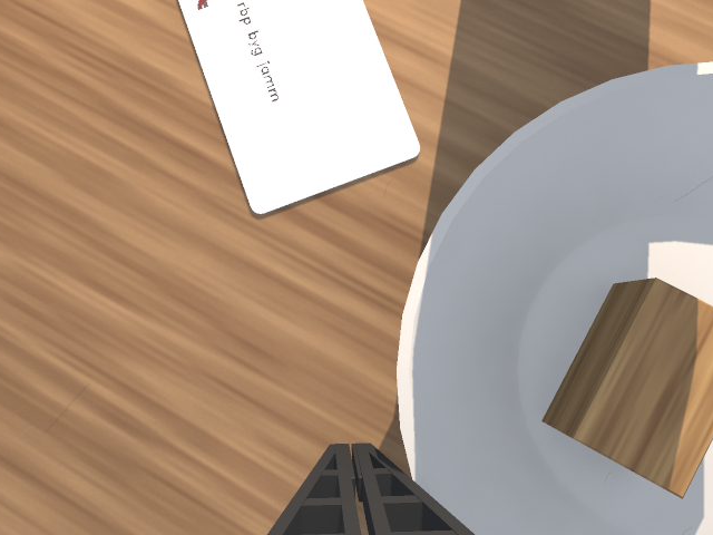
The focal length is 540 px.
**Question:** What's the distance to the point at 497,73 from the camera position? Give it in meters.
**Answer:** 0.167 m.

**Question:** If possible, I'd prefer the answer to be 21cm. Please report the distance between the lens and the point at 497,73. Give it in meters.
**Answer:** 0.167 m.

